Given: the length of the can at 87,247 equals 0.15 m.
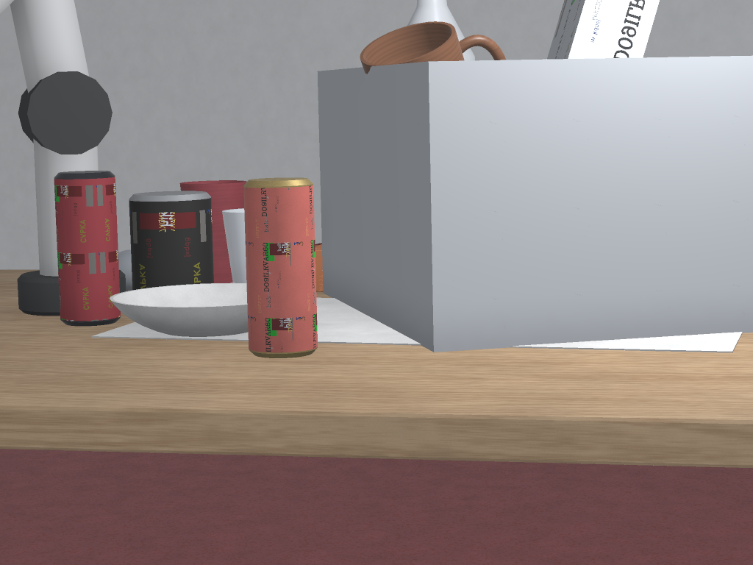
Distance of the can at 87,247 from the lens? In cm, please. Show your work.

Real size ≈ 15.0 cm (given)
Edge pixels: (84, 170), (90, 325)
Size in pixels = sqrt((90 - 84)^2 + (325 - 170)^2) = 155 px
Focal length ≈ 1630 px
Depth = focal length * real size / size in pixels = 1630 * 15.0 / 155 = 157.7 cm
